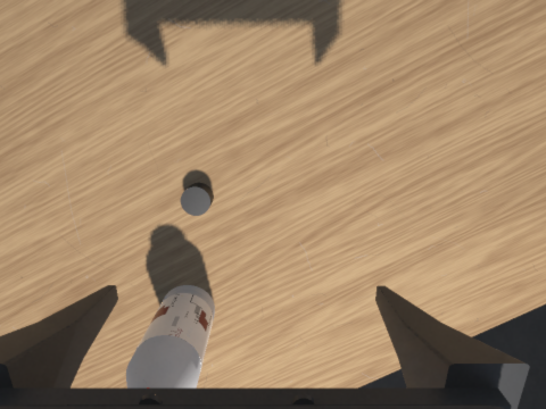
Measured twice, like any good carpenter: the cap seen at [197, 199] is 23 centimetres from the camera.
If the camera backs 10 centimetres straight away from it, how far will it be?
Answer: 33 centimetres
